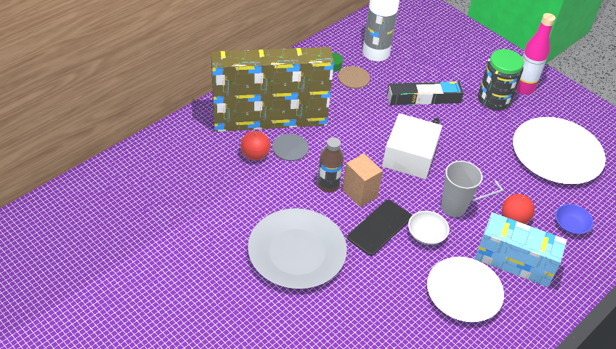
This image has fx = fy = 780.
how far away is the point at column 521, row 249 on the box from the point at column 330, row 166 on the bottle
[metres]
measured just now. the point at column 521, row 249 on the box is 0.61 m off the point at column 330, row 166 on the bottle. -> 0.61 m
